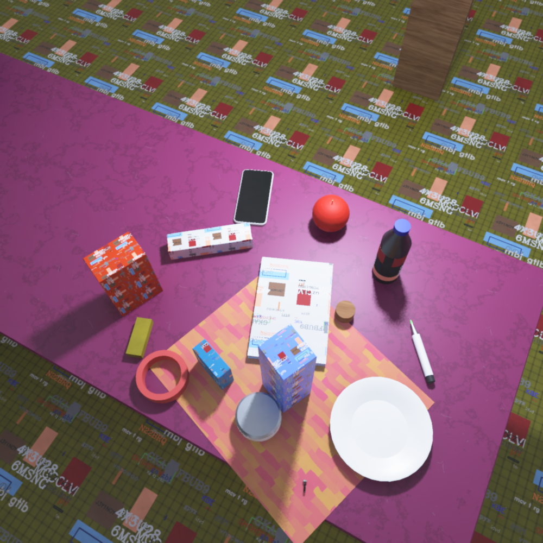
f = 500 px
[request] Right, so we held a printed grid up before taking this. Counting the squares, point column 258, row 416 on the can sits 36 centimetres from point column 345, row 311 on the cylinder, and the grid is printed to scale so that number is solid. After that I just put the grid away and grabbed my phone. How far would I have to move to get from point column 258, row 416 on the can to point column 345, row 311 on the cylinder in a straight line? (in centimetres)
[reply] 36 centimetres.
